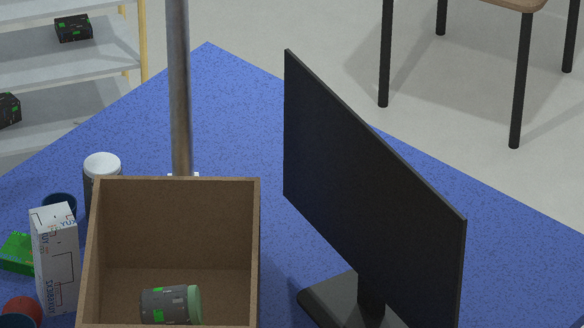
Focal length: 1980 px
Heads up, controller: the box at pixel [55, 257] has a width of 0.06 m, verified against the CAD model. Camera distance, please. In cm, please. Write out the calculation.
Real span = 6.0 cm (from the question)
Endpoints: (34, 261), (79, 257)
Span in pixels = √((79 − 34)² + (261 − 257)²) = 45 px
Depth = focal length × real span ÷ span in pixels = 1980 × 6.0 ÷ 45 = 264.0 cm
